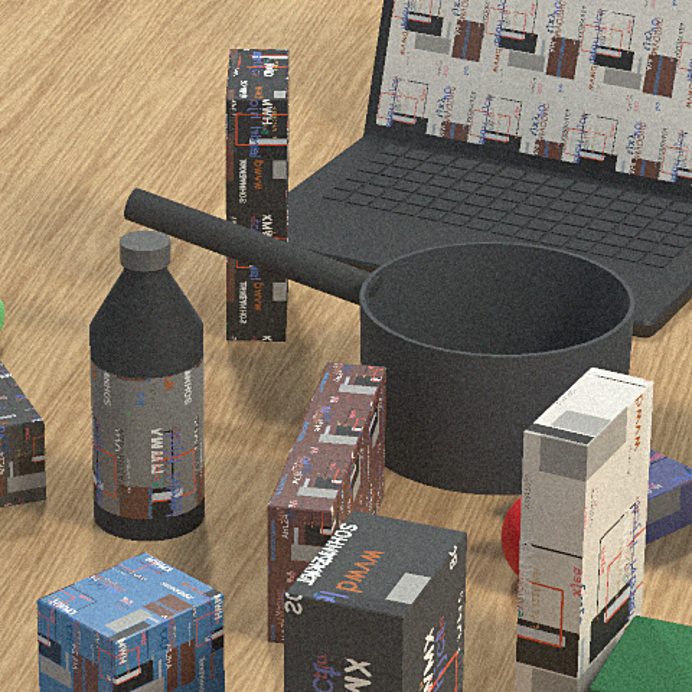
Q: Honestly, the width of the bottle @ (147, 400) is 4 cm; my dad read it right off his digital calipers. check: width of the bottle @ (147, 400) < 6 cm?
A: Yes
